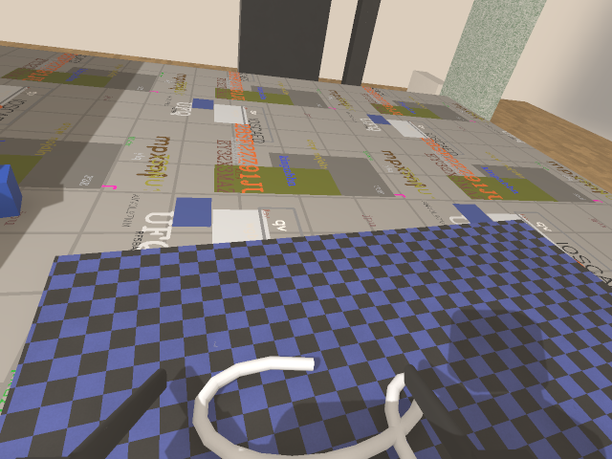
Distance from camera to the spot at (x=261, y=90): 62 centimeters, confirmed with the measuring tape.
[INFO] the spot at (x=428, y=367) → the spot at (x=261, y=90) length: 55.2 centimeters.
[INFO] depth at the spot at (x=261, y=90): 62 centimeters.
